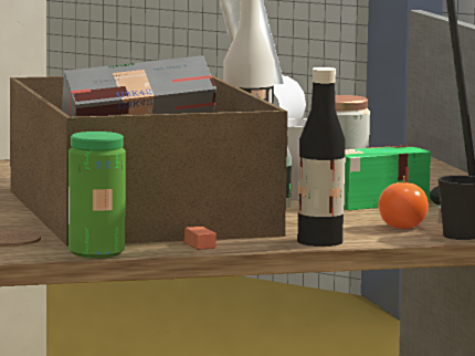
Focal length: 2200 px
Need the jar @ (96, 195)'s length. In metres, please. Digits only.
0.16
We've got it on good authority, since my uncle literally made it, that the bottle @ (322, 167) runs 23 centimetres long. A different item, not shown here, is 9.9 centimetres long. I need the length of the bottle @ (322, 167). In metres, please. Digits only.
0.23
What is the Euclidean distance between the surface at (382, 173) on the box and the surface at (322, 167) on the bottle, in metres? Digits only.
0.29
